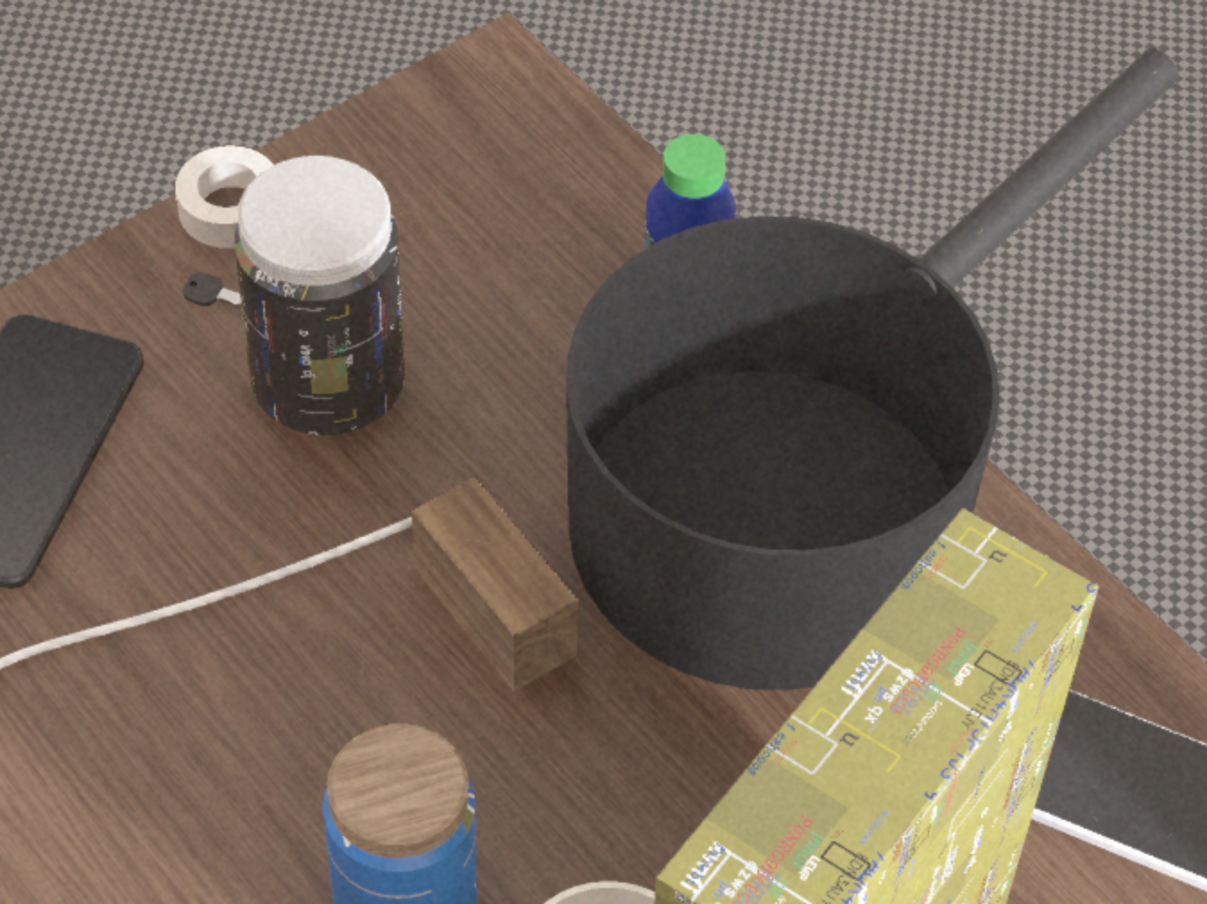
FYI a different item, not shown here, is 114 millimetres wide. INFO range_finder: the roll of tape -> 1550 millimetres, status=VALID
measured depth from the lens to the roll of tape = 1550 millimetres.
